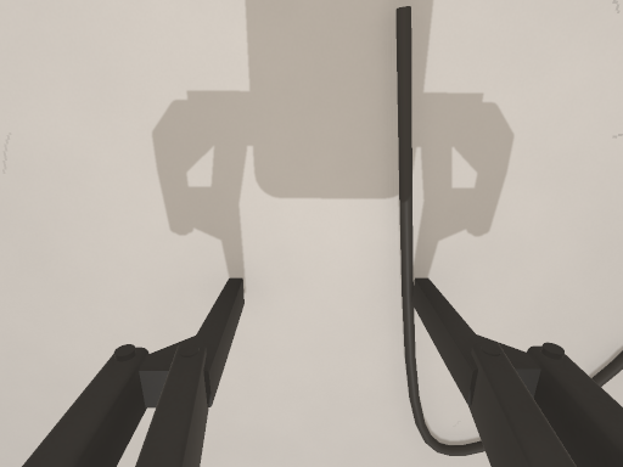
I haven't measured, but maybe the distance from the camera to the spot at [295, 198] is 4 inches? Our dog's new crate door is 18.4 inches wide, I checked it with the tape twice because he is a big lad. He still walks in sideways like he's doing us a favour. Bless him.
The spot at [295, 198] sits 4.8 inches from the camera.
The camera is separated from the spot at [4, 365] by 5.8 inches.
